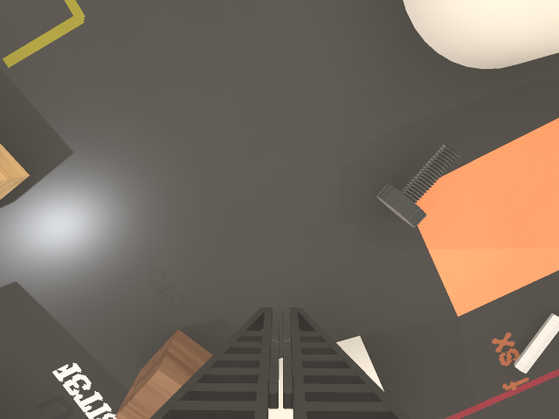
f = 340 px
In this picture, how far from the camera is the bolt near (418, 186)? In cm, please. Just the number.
12.7
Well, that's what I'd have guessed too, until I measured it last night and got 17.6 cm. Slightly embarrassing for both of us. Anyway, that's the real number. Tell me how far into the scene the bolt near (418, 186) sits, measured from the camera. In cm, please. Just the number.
17.6
